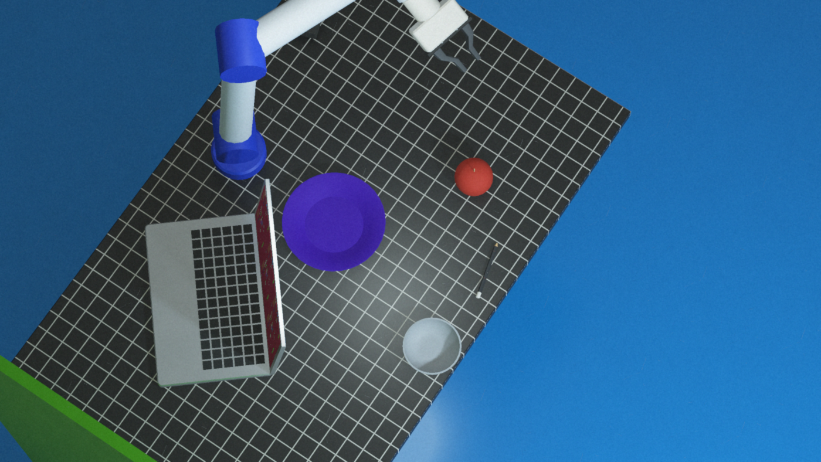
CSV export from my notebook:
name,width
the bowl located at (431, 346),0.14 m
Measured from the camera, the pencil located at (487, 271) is 5.61 m away.
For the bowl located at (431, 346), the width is 0.14 m.
